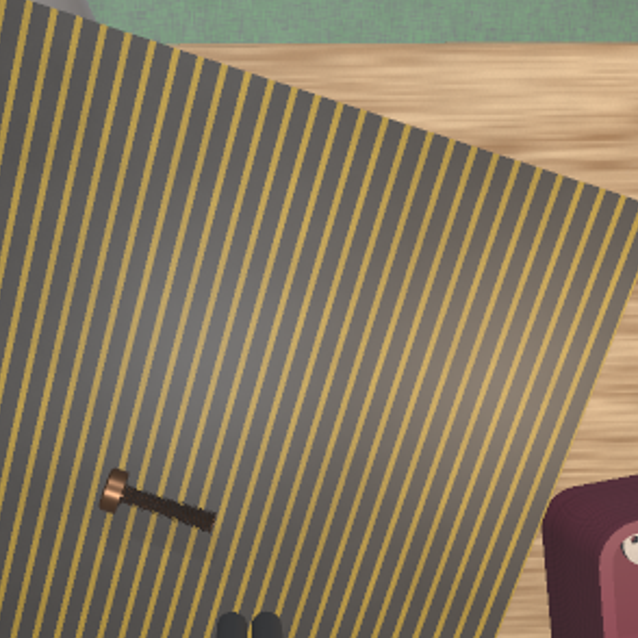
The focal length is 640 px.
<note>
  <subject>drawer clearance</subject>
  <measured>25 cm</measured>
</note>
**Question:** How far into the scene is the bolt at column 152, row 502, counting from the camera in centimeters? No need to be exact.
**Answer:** about 26 cm

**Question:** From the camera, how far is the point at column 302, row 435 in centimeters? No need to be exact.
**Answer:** about 28 cm

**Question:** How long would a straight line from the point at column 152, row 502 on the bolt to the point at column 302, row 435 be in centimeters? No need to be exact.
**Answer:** about 7 cm

